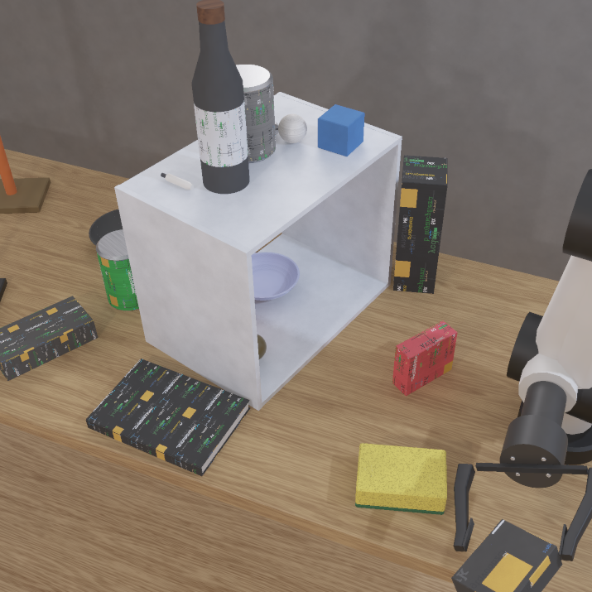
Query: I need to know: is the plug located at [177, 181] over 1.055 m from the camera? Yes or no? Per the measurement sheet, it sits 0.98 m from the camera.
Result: no
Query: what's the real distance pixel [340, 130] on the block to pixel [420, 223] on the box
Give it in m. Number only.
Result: 0.216
